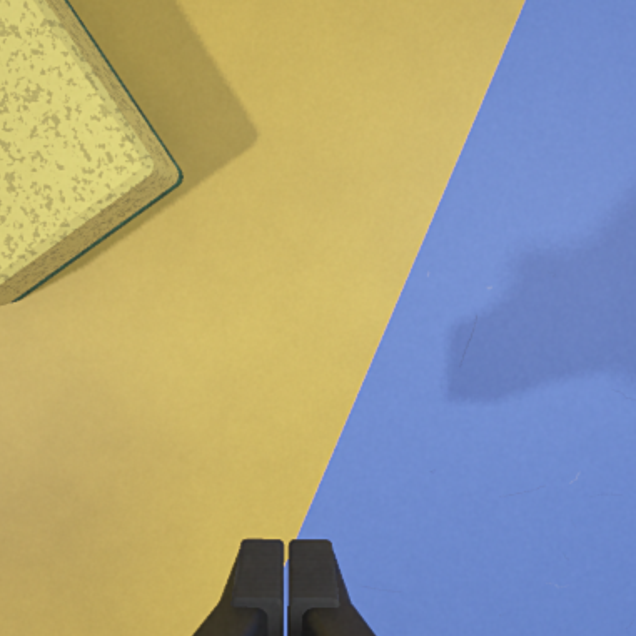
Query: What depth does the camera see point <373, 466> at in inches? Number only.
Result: 7.6
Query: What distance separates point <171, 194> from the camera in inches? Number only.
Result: 6.9
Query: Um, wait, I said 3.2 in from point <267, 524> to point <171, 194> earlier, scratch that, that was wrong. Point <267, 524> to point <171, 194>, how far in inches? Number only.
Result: 4.6
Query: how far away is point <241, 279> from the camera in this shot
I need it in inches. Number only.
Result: 7.1
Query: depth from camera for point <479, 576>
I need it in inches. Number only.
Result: 7.9
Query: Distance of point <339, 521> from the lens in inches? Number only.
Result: 7.7
